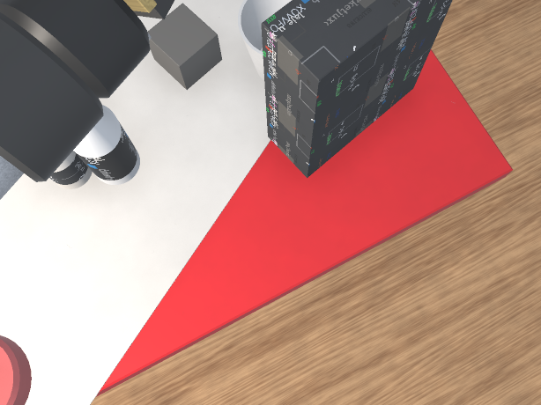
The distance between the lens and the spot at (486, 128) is 1.52 m.
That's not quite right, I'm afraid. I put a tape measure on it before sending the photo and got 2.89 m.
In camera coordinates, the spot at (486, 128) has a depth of 2.89 m.
